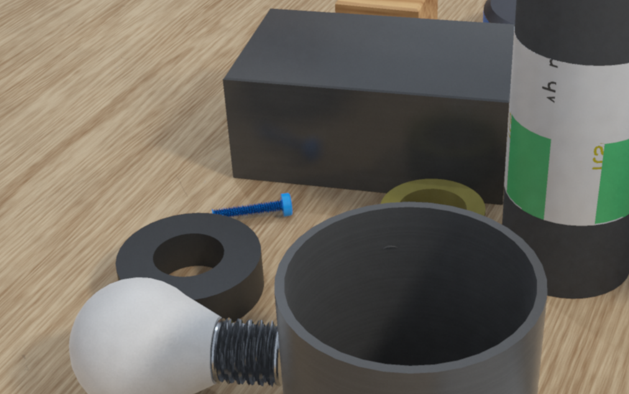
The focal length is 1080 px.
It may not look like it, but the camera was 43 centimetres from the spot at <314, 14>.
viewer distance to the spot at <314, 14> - 43 centimetres.
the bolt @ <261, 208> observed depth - 38.7 centimetres.
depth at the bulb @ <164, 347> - 29.1 centimetres.
